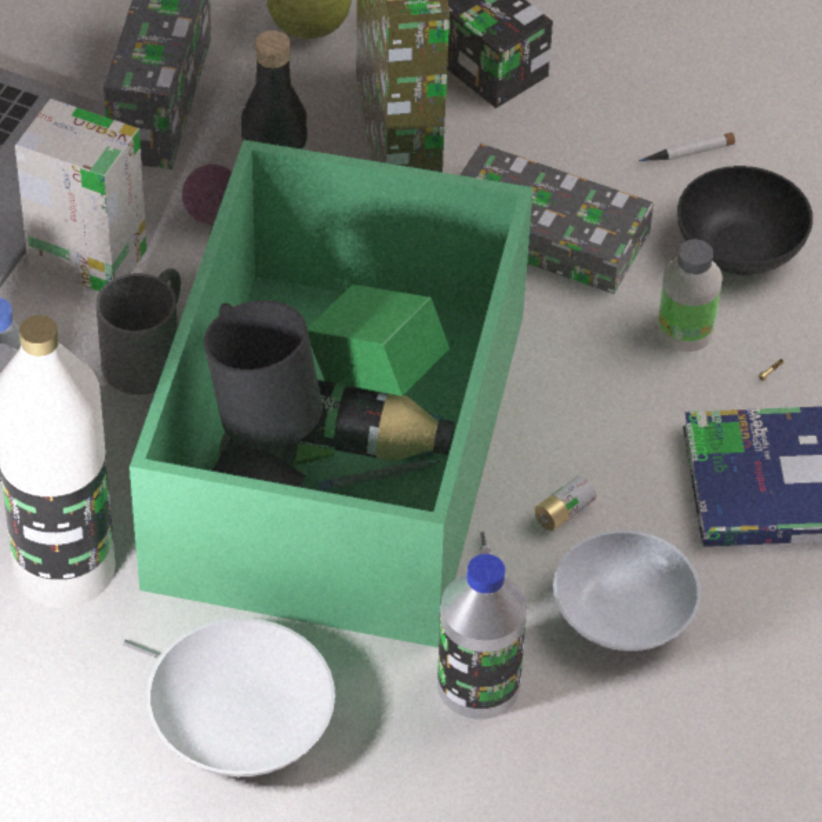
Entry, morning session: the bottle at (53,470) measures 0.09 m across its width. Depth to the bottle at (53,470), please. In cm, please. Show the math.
True span ~ 9.0 cm, as given
Opposite edges: (0, 467), (106, 454)
Span in pixels = sqrt((106 - 0)**2 + (467 - 454)**2) = 107 px
Focal length ~ 3110 px
Depth = focal length * true span / span in pixels = 3110 * 9.0 / 107 = 261.6 cm
